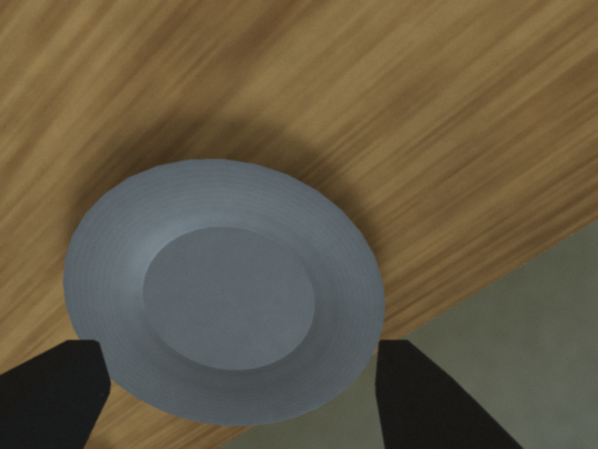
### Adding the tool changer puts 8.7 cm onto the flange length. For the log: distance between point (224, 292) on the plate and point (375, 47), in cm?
Roughly 14.8 cm in a straight line.

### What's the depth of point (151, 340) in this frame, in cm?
Estimated at 21.3 cm.

